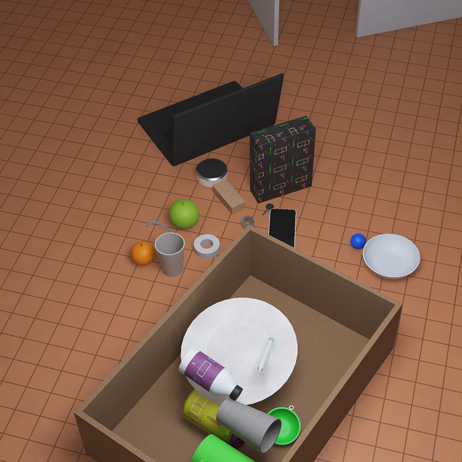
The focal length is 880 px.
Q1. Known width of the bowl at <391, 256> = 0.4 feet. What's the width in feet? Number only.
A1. 0.4

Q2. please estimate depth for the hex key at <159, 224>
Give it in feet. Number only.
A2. 6.6

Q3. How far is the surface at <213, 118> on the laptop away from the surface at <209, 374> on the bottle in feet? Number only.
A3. 2.4

